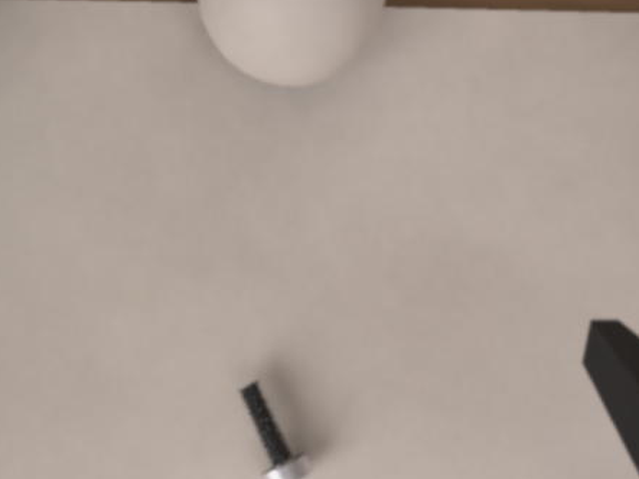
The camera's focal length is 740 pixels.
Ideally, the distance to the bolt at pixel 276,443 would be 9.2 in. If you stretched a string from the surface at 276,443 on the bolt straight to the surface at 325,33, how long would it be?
2.9 in

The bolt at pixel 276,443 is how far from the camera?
5.4 in

